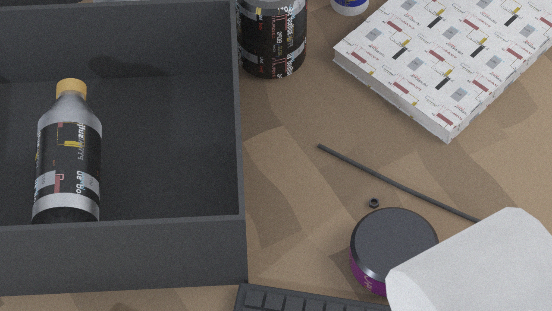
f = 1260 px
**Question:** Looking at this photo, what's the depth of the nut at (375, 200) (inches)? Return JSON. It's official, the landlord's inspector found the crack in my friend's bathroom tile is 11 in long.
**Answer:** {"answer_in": 49.6}

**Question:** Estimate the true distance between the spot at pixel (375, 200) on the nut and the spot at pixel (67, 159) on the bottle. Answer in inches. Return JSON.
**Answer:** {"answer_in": 12.1}

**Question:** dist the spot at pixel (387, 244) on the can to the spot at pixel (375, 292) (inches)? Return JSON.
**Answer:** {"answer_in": 1.8}

